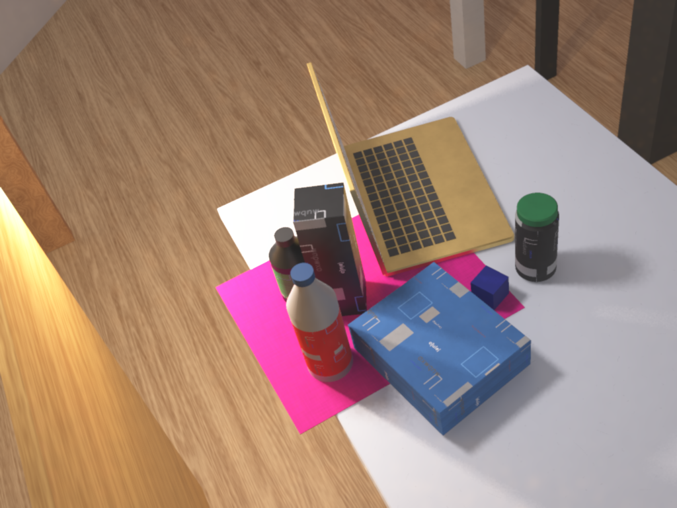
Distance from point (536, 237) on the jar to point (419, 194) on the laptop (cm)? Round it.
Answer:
Around 28 cm
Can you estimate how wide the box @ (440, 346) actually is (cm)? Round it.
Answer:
Around 20 cm
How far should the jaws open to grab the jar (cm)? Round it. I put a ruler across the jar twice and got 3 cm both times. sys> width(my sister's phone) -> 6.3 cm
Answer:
3 cm
